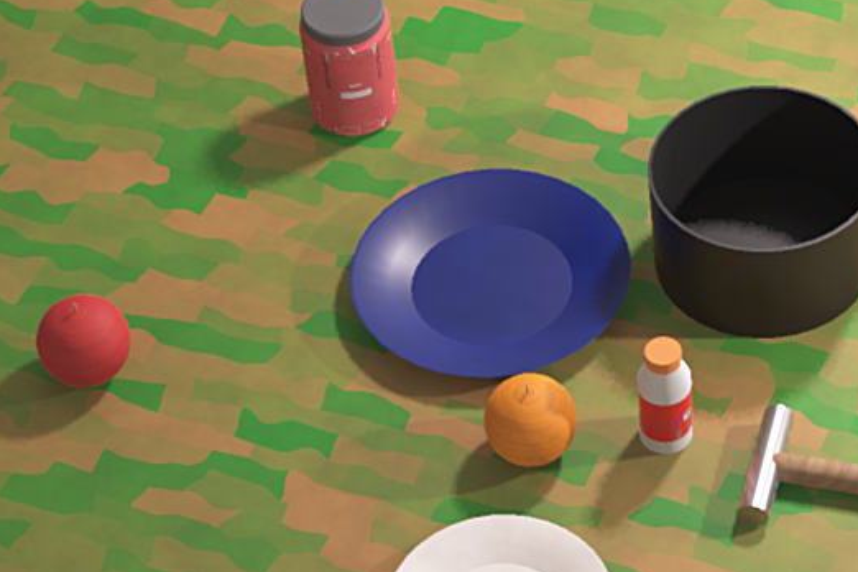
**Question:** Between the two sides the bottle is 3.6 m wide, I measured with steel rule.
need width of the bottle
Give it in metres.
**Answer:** It looks closer to 0.04 m, so I'd double-check that 3.6 m.

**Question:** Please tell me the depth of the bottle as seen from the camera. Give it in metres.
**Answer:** about 2.64 m

